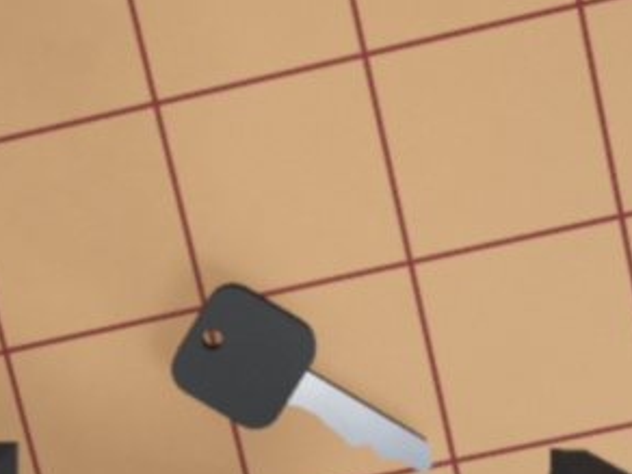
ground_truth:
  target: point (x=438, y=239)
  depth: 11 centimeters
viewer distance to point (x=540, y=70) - 11 centimeters
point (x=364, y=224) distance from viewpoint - 11 centimeters
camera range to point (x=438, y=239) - 11 centimeters
